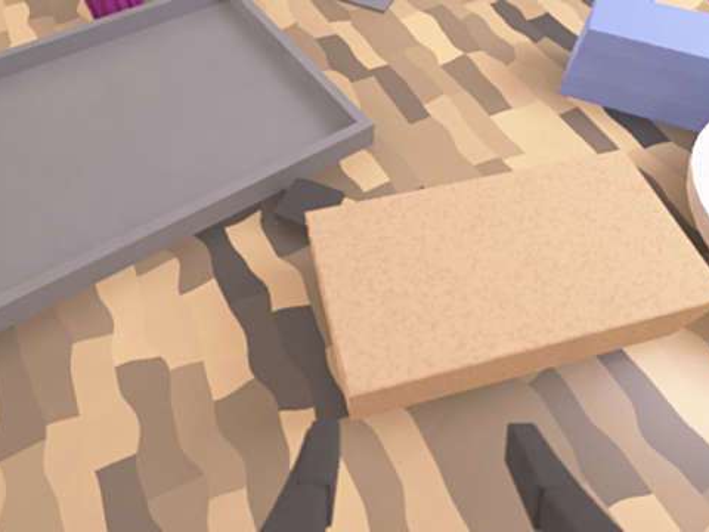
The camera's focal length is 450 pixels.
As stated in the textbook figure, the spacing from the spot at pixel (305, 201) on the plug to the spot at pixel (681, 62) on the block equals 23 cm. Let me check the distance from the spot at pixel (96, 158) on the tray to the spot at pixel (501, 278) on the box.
About 23.8 cm.
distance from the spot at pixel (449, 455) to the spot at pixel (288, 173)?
About 16.6 cm.
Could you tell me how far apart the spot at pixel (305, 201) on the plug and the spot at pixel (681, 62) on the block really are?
23 cm.
